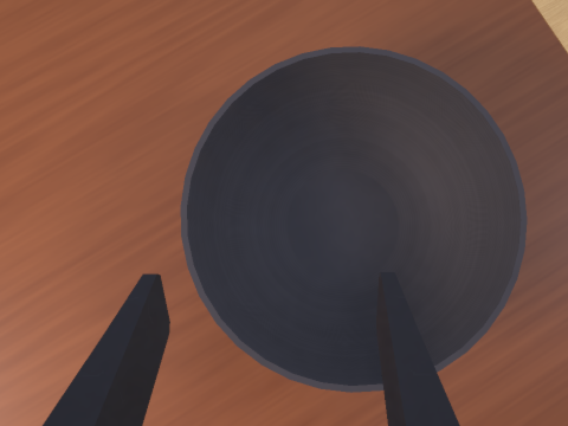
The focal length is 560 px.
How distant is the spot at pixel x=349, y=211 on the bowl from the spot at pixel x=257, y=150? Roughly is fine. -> 0.06 m.
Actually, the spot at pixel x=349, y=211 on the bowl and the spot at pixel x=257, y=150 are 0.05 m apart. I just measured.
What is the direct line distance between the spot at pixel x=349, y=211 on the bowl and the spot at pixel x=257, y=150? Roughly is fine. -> 0.05 m.
